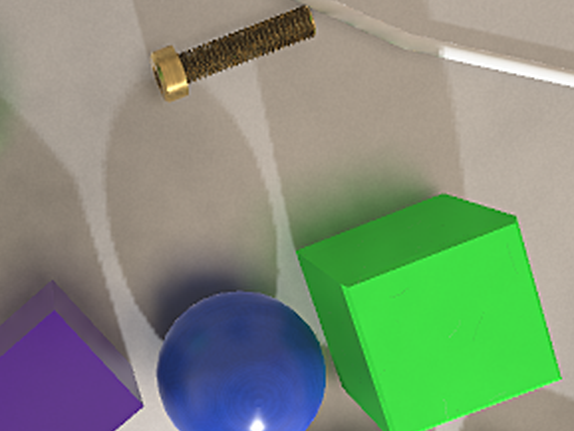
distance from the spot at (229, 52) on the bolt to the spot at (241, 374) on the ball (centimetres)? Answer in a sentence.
Between the spot at (229, 52) on the bolt and the spot at (241, 374) on the ball, the distance is 7.4 cm.
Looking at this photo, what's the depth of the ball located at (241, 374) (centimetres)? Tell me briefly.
The depth of the ball located at (241, 374) is 20.8 cm.
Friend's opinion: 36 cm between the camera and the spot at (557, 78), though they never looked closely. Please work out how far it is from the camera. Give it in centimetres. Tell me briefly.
The spot at (557, 78) sits 25.3 cm from the camera.
